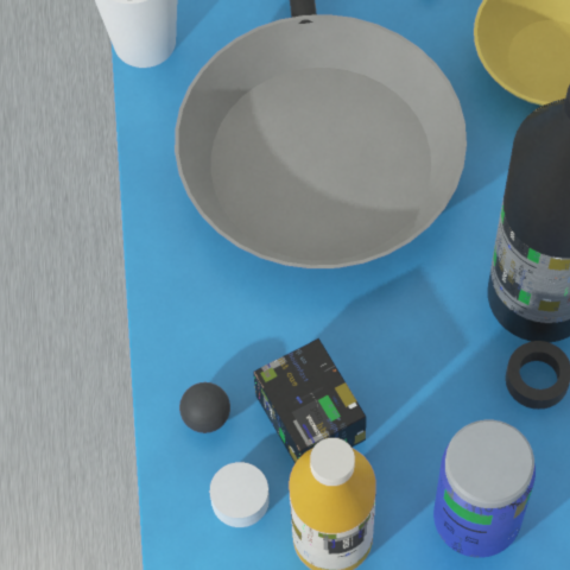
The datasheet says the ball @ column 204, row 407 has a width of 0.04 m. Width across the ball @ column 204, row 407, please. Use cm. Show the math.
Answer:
Actual size ≈ 4.0 cm (given)
Answer: 4.0 cm
